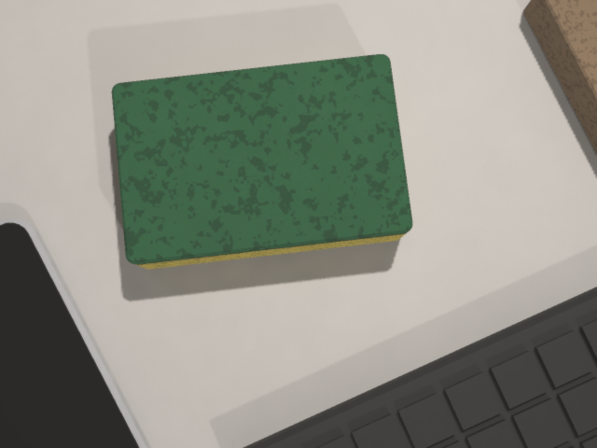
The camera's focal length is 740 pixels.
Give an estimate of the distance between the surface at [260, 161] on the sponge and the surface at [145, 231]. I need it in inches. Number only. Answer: 1.9
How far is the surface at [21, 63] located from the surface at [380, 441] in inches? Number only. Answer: 8.3
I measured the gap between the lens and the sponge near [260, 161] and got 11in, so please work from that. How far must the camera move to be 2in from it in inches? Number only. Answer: 9
